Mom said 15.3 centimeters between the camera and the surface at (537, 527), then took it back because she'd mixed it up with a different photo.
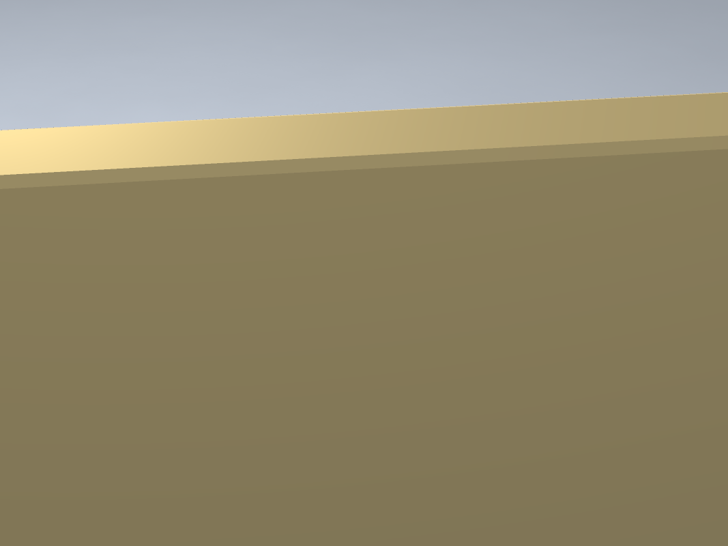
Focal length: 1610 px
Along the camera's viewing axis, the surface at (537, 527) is 23.5 centimeters out.
